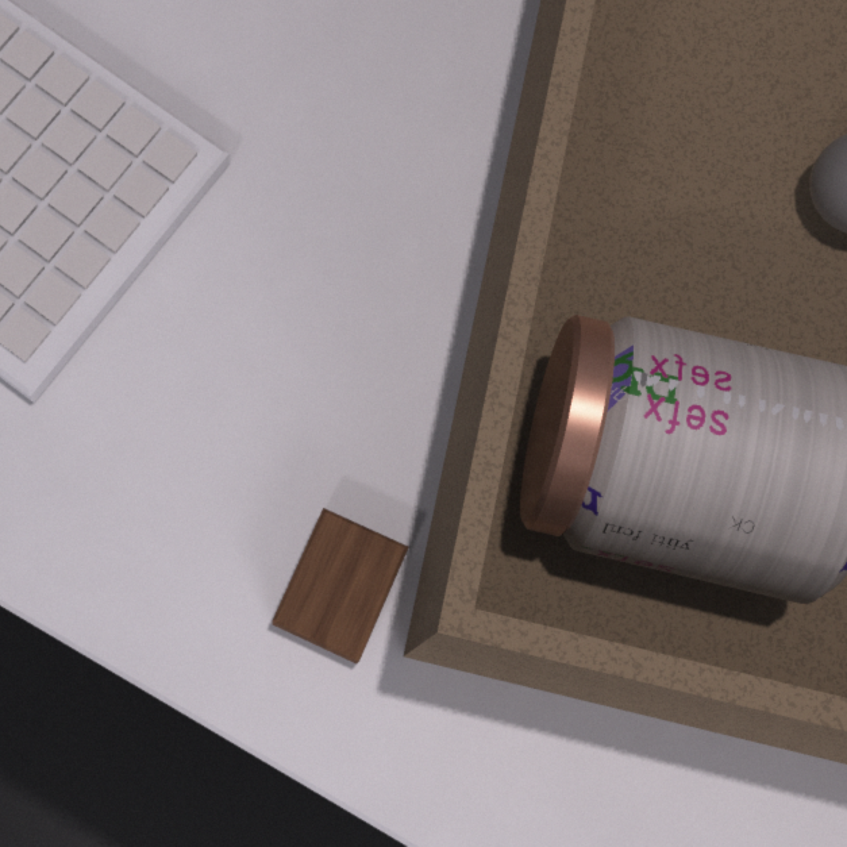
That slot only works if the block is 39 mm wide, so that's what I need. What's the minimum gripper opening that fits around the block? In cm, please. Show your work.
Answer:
Depth ≈ 56.0 cm
Edge pixels: (297, 566), (382, 605)
Span in pixels = √((382 − 297)² + (605 − 566)²) = 94 px
Focal length ≈ 1490 px
Real span = depth × span in pixels ÷ focal length = 56.0 × 94 ÷ 1490 = 3.5 cm
